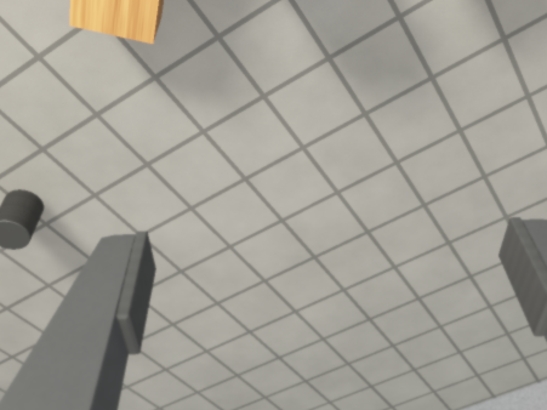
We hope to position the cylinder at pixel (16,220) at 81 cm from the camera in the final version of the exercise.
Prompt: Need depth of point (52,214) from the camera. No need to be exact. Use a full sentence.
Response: The distance between the lens and point (52,214) is 43 cm.

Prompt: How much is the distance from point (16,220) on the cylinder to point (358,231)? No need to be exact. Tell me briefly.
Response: Straight-line distance, point (16,220) on the cylinder to point (358,231): 25 cm.

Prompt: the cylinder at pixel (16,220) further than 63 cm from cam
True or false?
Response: false

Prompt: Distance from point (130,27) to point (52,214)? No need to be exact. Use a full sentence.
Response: As the crow flies, point (52,214) to point (130,27) is 19 cm.

